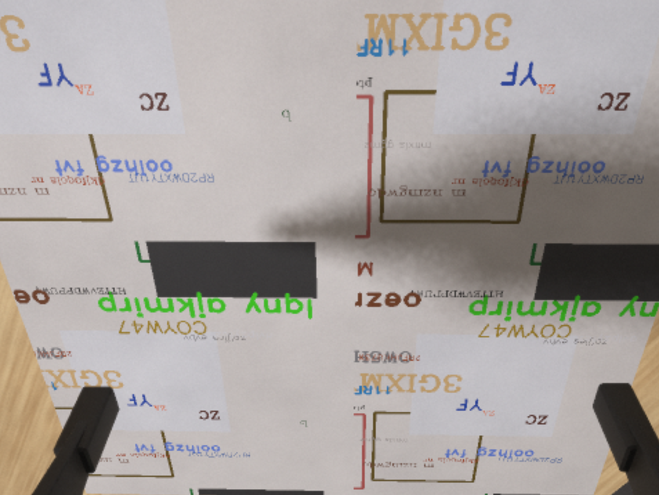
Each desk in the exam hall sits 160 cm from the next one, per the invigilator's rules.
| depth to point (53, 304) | 20.5 cm |
